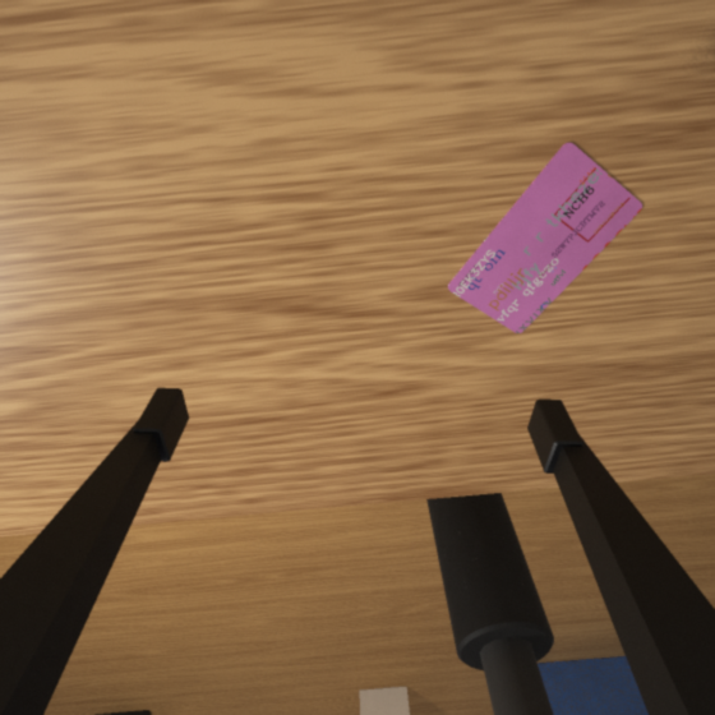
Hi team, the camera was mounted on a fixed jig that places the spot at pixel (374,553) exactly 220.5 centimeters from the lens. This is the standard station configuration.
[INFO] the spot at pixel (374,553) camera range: 220.5 centimeters
